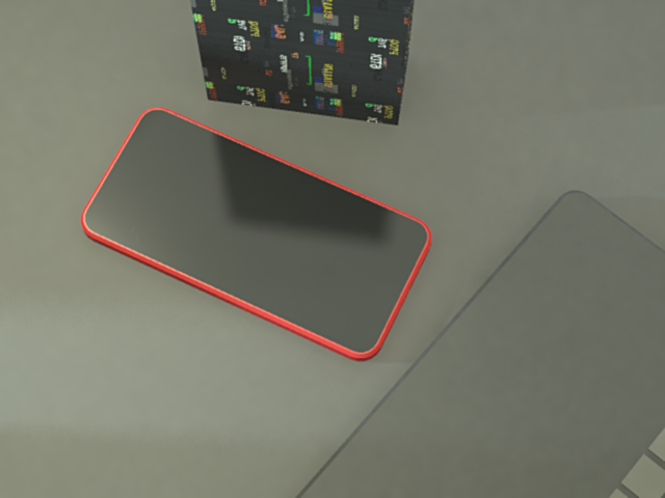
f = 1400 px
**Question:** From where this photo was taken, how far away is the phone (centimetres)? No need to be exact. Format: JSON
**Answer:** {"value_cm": 62}

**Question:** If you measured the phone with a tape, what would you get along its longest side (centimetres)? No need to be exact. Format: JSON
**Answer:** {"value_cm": 15}

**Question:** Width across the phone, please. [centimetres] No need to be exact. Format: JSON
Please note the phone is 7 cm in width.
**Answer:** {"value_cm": 7}

